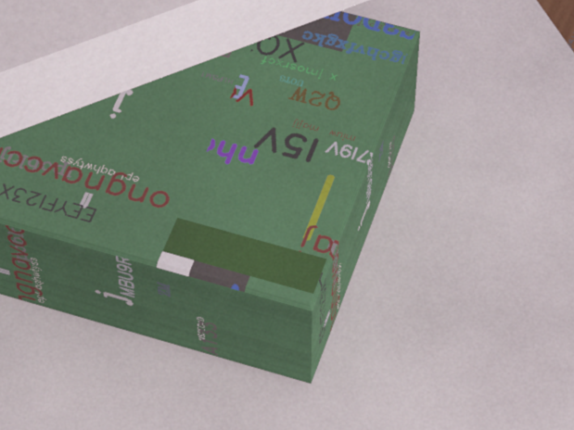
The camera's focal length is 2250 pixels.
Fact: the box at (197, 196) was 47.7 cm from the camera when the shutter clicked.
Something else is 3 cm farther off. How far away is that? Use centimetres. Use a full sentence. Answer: It works out to 50.7 cm.
